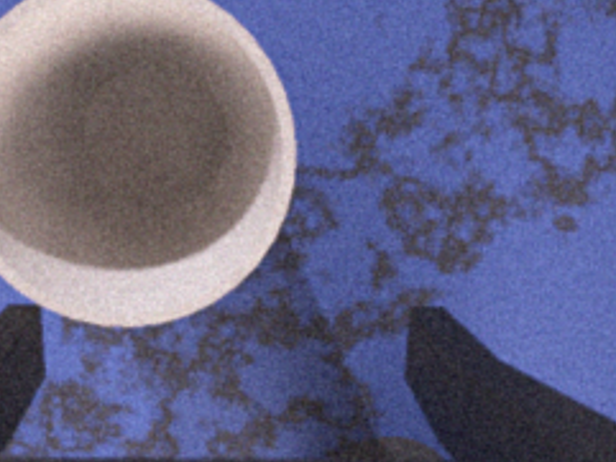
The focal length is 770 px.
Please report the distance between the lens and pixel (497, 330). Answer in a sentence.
The camera is 12.1 inches from pixel (497, 330).

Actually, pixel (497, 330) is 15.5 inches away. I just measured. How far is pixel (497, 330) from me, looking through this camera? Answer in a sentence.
It's 15.5 inches away.

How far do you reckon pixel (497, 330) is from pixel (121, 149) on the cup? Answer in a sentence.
I get 8 inches.

